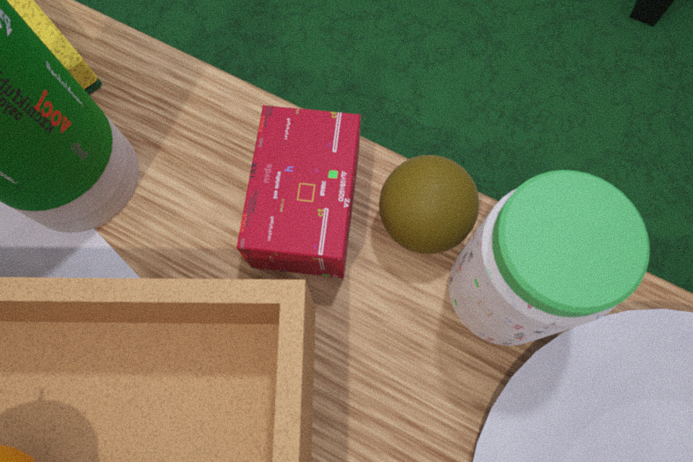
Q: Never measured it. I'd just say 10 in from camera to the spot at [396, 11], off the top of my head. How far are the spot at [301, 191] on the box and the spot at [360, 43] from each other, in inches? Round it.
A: 43 in.
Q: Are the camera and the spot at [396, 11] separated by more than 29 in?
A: Yes.
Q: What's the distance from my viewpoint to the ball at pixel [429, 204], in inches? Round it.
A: 11 in.
